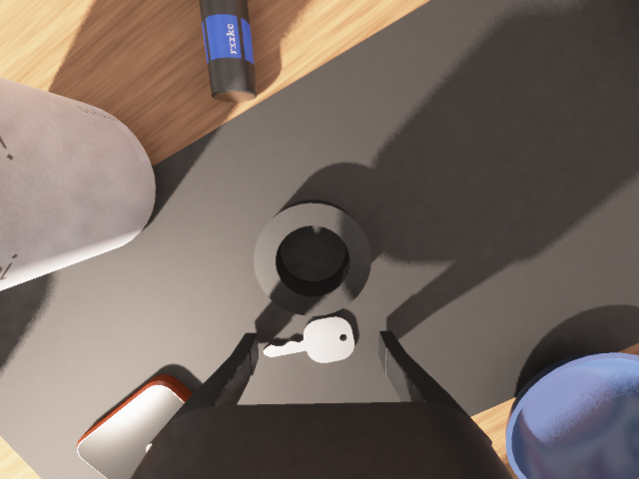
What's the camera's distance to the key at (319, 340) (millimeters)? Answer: ~150 mm
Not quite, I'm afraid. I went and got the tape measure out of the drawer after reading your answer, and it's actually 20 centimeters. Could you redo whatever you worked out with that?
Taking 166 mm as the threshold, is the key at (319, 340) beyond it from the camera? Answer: yes
